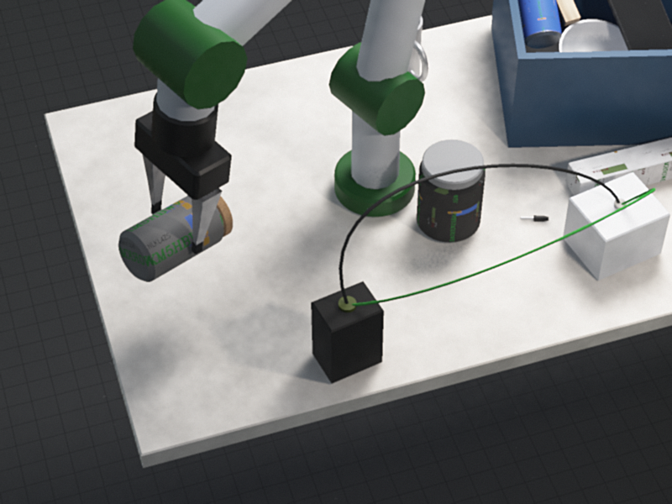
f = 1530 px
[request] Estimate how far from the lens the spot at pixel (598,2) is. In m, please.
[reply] 2.3 metres
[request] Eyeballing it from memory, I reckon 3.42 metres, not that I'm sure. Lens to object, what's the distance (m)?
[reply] 2.3 metres
